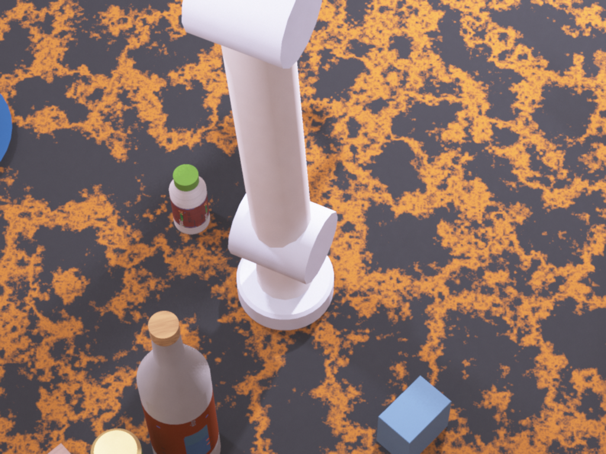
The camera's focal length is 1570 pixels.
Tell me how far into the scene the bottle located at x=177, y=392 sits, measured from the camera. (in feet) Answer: About 5.2 ft.
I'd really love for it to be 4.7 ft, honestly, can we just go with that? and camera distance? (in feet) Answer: About 5.2 ft.
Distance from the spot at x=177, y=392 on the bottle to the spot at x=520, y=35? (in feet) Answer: About 2.5 ft.
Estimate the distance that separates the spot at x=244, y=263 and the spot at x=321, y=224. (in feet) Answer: About 0.6 ft.
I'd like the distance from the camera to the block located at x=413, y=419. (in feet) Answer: About 5.6 ft.
